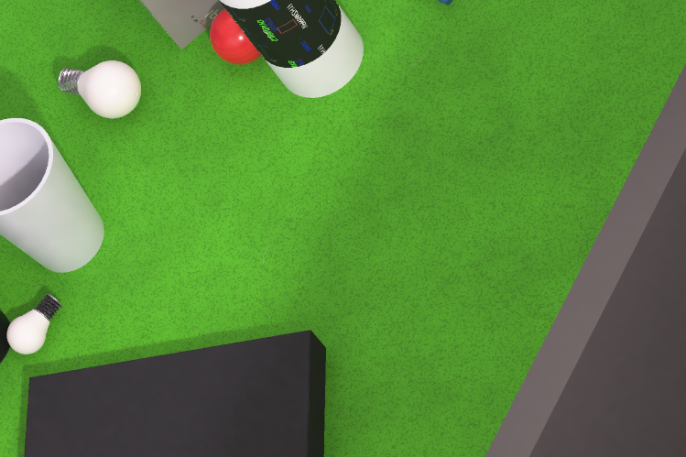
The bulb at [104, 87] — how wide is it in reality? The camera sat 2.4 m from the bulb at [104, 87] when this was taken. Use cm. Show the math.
Depth = 240.0 cm (from the question)
Opposite edges: (99, 63), (99, 114)
Span in the image = 114 - 63 = 51 px
Focal length ≈ 3600 px
Actual span = depth · span in the image / focal length = 240.0 · 51 / 3600 = 3.4 cm
